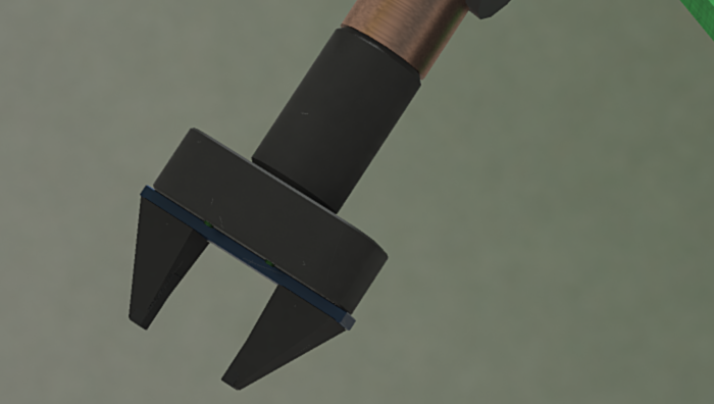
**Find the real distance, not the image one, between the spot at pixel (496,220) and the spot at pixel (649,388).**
Around 19 cm, point to point.

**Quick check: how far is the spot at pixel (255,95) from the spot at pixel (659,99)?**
It comes to 35 cm.

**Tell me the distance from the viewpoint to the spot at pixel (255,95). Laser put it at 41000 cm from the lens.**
About 222 cm, going by the photo. Is 41000 cm a typo?

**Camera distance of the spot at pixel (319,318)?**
The depth is 112 cm.

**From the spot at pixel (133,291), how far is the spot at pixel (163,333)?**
Around 100 cm.

